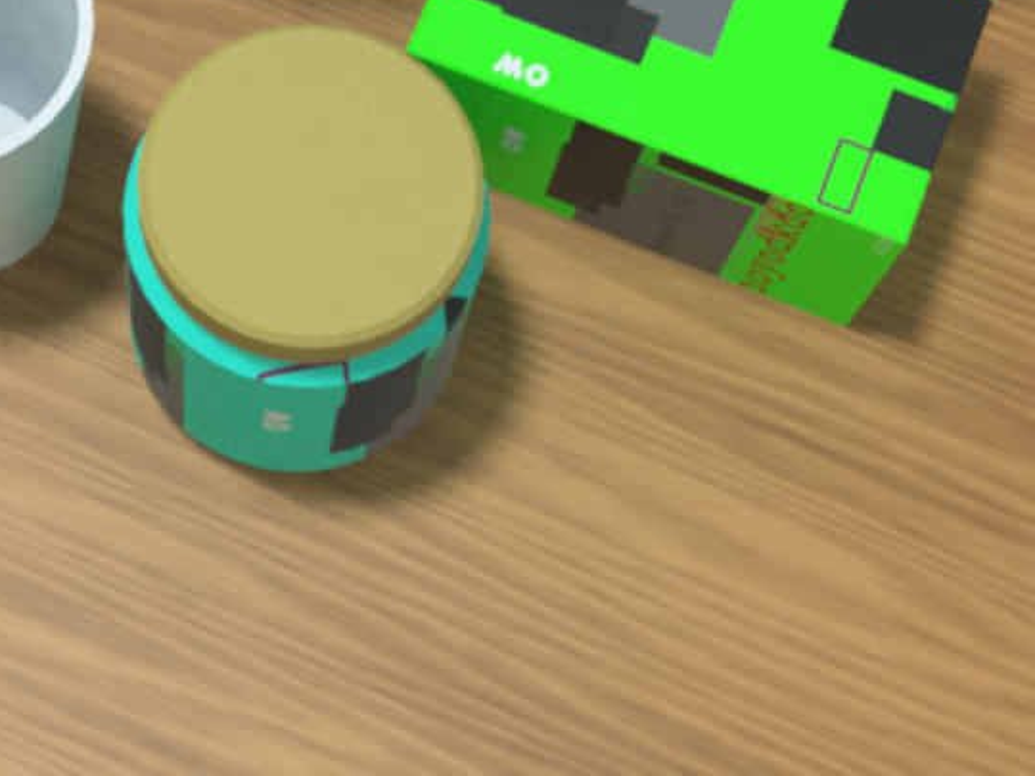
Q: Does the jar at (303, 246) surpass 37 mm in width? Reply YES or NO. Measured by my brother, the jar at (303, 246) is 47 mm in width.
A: YES
